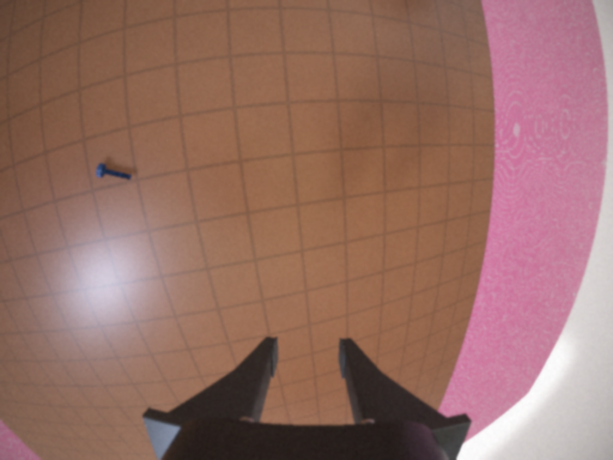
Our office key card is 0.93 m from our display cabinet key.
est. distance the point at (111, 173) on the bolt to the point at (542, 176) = 2.382 m.
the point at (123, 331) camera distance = 0.238 m.
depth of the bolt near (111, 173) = 0.188 m.
